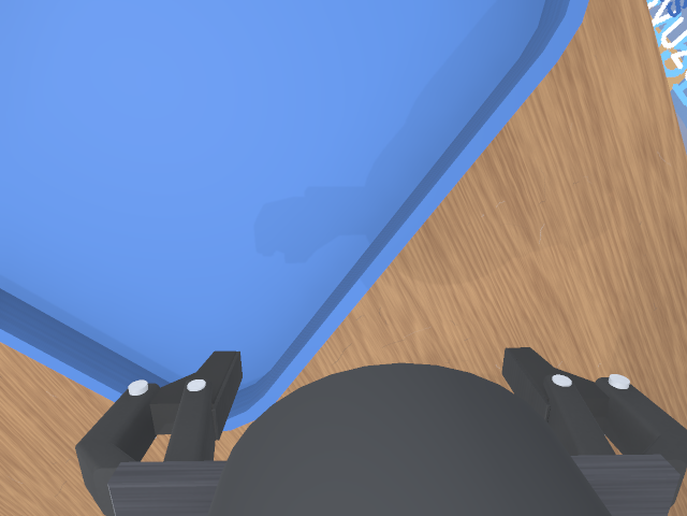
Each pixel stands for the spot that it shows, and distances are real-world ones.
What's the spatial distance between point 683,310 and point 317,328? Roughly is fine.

approx 17cm

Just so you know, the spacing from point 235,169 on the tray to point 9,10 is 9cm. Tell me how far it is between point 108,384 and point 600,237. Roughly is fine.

21cm

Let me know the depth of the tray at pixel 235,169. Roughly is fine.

16cm from the camera.

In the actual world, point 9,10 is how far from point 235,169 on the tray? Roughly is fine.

The answer is 9cm.

